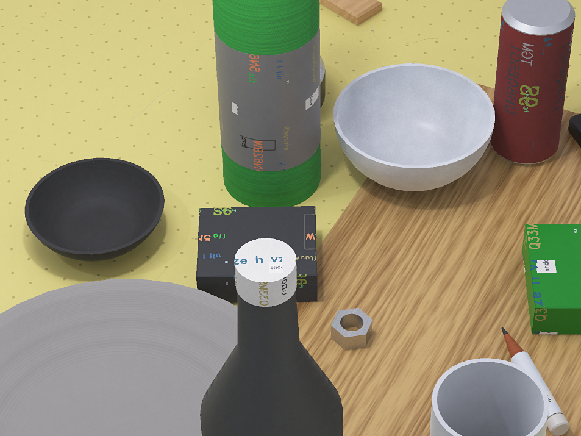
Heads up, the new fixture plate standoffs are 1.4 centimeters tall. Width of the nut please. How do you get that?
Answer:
Depth ≈ 114.9 cm
Opposite edges: (331, 328), (372, 328)
Size in pixels = 372 − 331 = 41 px
Focal length ≈ 1650 px
True size = depth × size in pixels ÷ focal length = 114.9 × 41 ÷ 1650 = 2.9 cm
